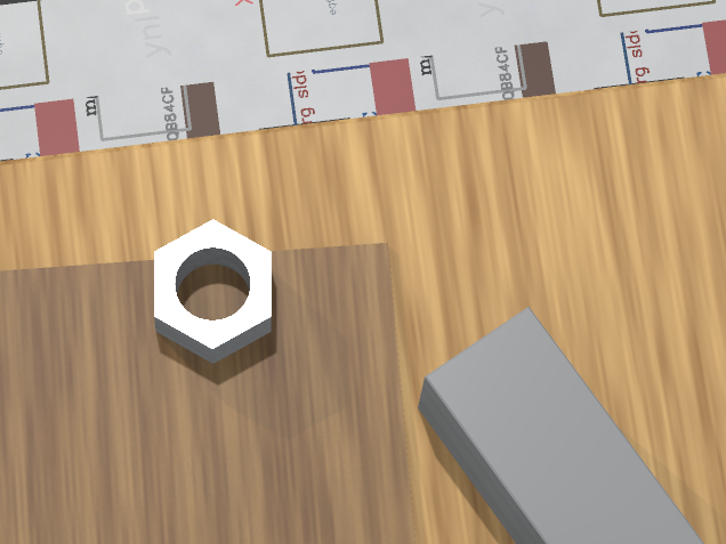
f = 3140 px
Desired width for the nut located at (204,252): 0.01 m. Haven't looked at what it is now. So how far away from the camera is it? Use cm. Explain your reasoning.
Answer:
Real span ~ 3.2 cm
Edges: (154, 291), (271, 291)
Span in pixels = 271 - 154 = 117 px
Distance from the camera = focal length * real span / span in pixels = 3140 * 3.2 / 117 = 85.9 cm
